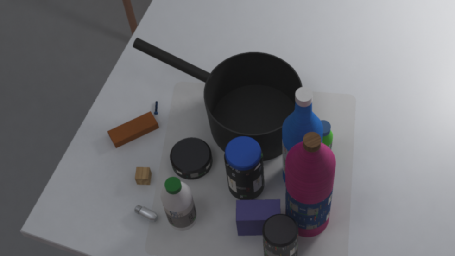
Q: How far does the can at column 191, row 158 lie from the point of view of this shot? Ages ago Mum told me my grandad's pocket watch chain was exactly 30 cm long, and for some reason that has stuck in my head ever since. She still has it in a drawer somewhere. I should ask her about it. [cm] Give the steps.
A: Actual size ≈ 8.4 cm
Edge pixels: (171, 163), (211, 153)
Size in pixels = √((211 − 171)² + (163 − 153)²) = 41 px
Focal length ≈ 750 px
Depth = focal length × actual size ÷ size in pixels = 750 × 8.4 ÷ 41 = 153.7 cm
